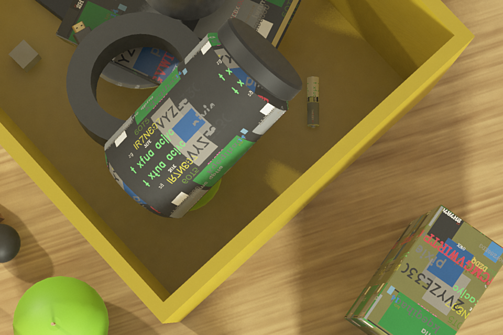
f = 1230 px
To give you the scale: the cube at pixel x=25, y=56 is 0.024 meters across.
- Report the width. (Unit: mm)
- 24 mm
